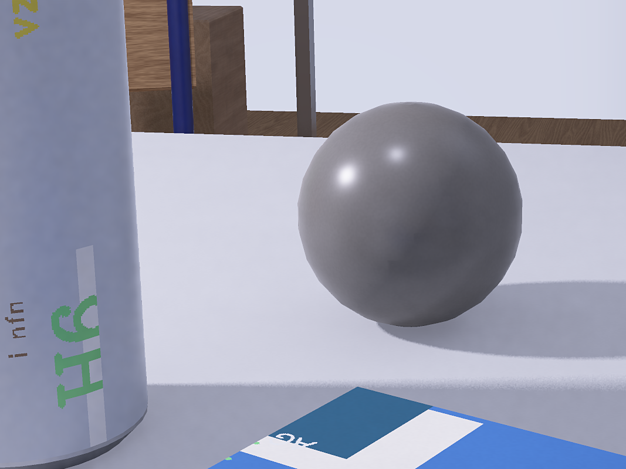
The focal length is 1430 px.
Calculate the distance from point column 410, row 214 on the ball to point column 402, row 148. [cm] About 1.6 cm.
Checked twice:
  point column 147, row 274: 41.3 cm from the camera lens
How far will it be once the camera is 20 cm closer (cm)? That would be 21.3 cm.
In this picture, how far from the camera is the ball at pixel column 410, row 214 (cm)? It's 33.3 cm away.
